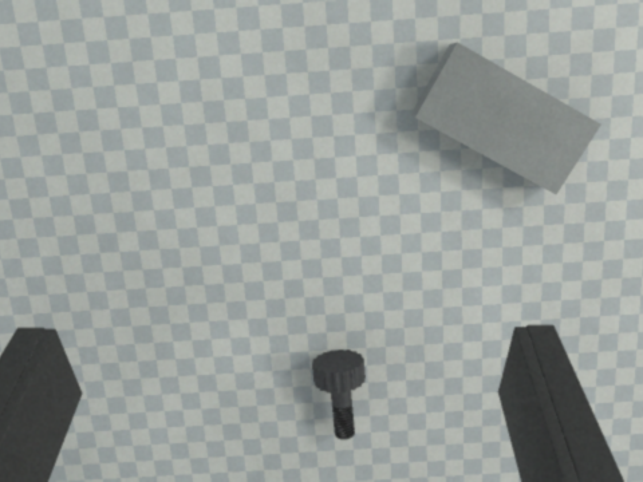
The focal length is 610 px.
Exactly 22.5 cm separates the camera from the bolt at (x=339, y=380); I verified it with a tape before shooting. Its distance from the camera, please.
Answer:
22.5 cm
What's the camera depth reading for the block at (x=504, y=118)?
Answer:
20.4 cm
